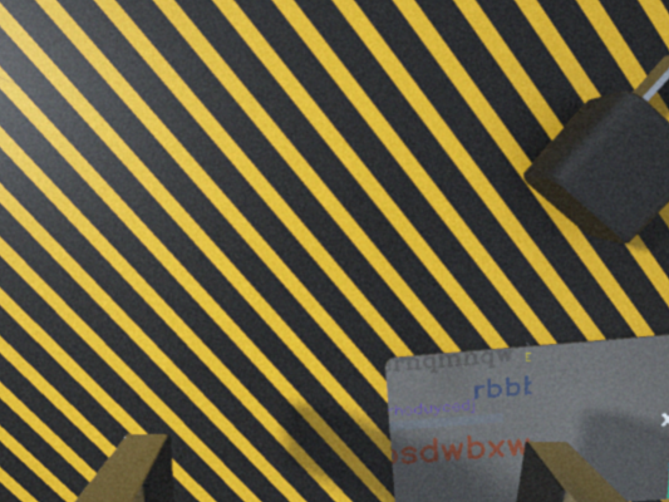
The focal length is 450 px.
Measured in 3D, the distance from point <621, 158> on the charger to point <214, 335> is 0.11 m.
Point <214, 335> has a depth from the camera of 0.13 m.
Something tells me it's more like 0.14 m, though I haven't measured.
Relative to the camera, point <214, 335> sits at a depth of 0.13 m.
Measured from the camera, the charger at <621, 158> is 0.1 m away.
